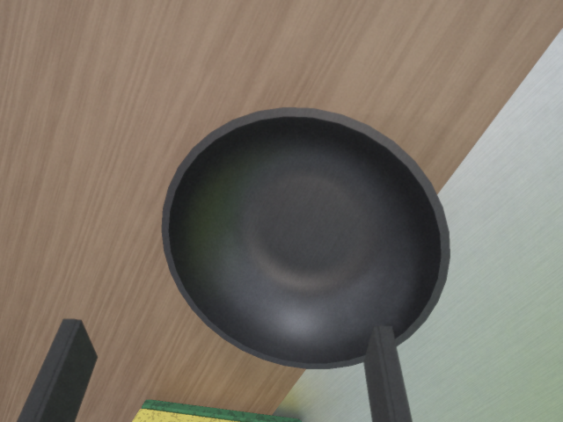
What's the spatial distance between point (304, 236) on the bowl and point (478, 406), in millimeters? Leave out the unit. 119
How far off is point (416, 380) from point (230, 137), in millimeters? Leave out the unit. 146
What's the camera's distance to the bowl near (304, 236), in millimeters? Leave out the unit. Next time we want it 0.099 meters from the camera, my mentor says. 192
